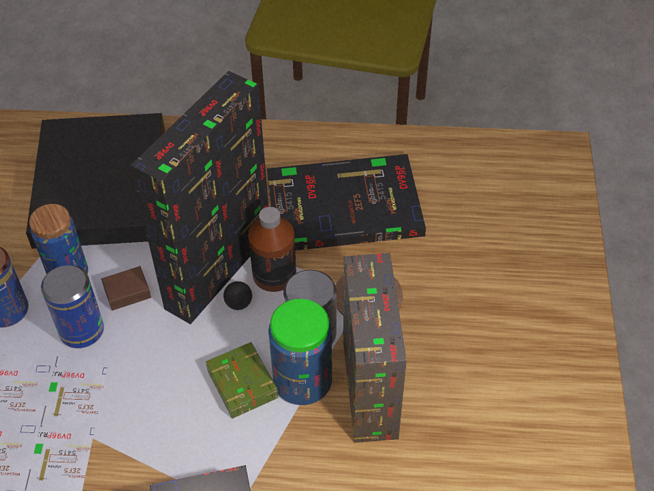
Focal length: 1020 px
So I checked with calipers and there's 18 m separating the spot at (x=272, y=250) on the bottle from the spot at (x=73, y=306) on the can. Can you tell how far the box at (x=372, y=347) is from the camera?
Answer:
1.24 m
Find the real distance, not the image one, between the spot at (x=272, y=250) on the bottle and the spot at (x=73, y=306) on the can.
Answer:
About 0.29 m, going by the photo. Is 18 m a typo?
